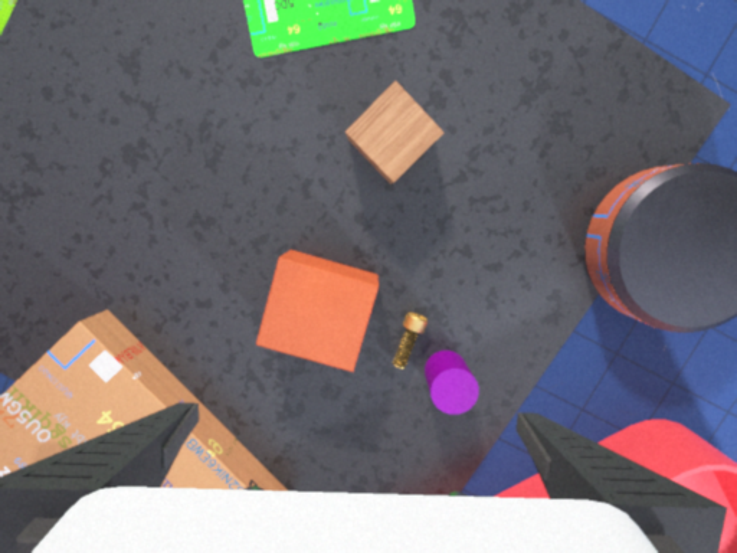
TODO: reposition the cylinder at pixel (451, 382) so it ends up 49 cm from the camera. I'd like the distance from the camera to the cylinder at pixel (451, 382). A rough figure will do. The camera is 26 cm from the cylinder at pixel (451, 382).
